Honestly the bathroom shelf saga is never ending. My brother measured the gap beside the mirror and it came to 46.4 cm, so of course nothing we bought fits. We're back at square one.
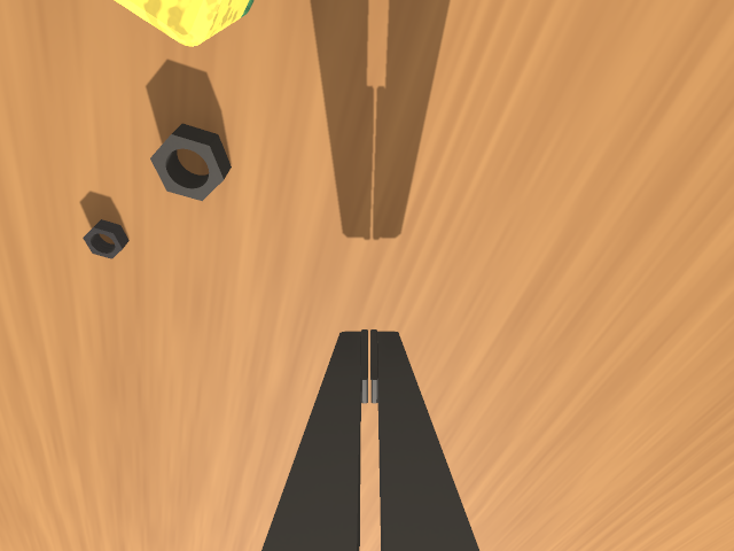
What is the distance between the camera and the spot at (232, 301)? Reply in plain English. Around 15.4 cm.
